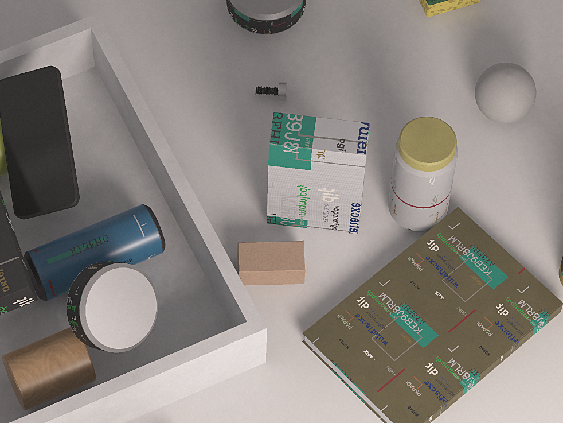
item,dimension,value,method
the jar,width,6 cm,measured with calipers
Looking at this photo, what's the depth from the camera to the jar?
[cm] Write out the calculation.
True size ≈ 6.0 cm (your figure)
Opposite edges: (392, 168), (453, 178)
Size in the image = sqrt((453 - 392)^2 + (178 - 168)^2) = 62 px
Focal length ≈ 2070 px
Distance from the camera = focal length * true size / size in the image = 2070 * 6.0 / 62 = 200.3 cm
